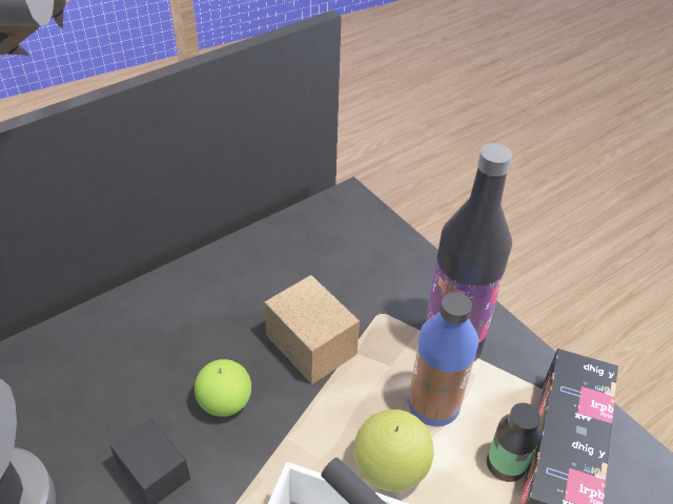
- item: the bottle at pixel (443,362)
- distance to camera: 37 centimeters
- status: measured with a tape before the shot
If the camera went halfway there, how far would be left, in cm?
18.5
